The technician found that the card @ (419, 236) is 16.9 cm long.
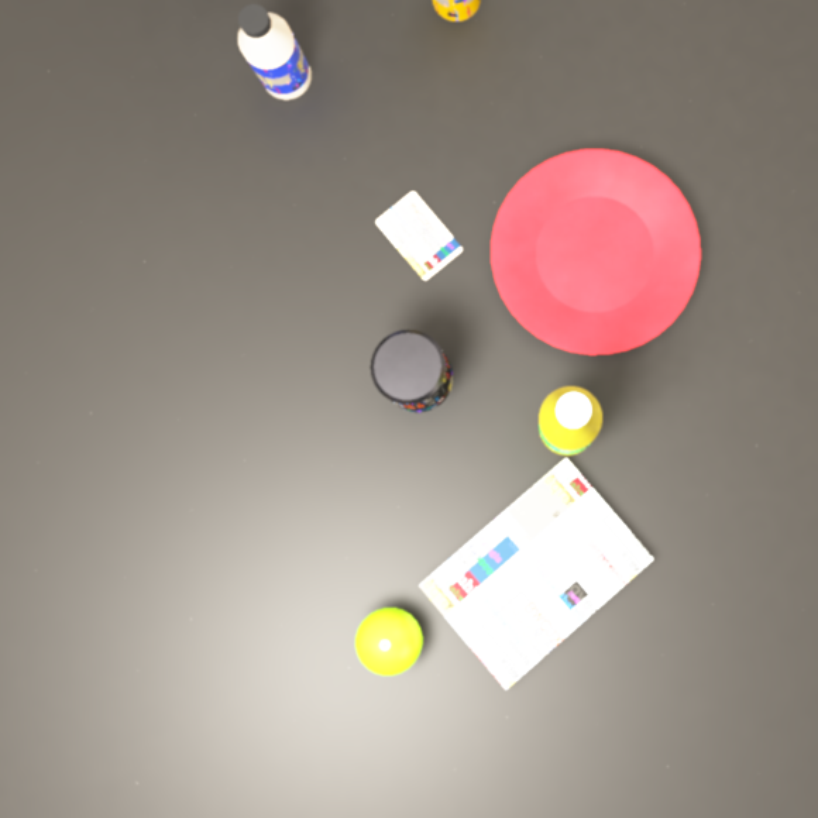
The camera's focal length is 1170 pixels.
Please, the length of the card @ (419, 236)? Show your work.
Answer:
Physical span = 16.9 cm, as given
So the length is 16.9 cm.
